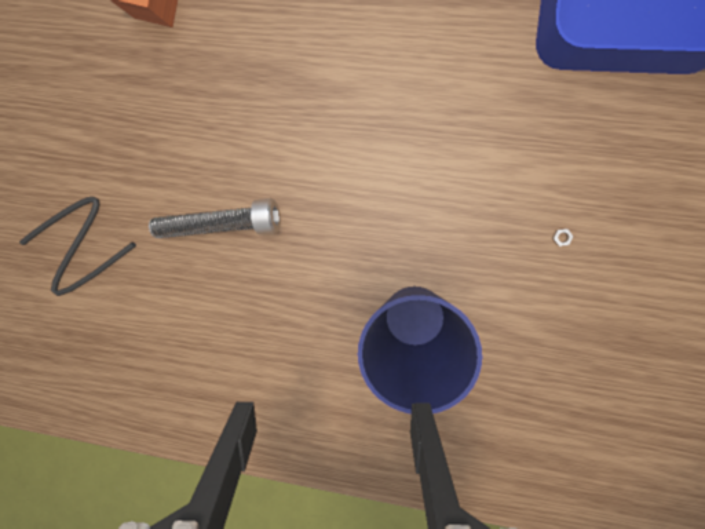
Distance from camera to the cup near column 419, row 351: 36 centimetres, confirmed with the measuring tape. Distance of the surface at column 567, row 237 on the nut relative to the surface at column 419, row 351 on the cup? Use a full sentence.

Between the surface at column 419, row 351 on the cup and the surface at column 567, row 237 on the nut, the distance is 15.8 centimetres.

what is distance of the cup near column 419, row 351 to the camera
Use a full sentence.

The depth at the cup near column 419, row 351 is 36 centimetres.

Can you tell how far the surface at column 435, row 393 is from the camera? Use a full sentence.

The depth at the surface at column 435, row 393 is 29 centimetres.

